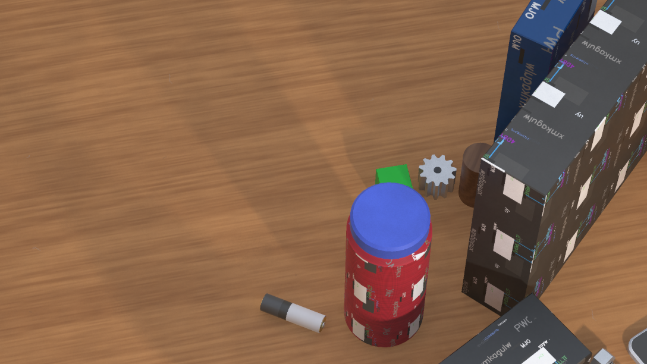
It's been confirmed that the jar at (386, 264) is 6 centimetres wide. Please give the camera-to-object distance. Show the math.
Real size = 6.0 cm, as given
Edges: (345, 263), (428, 266)
Size in the image = sqrt((428 - 345)^2 + (266 - 263)^2) = 83 px
Focal length ≈ 1690 px
Distance = focal length * real size / size in the image = 1690 * 6.0 / 83 = 122.2 cm
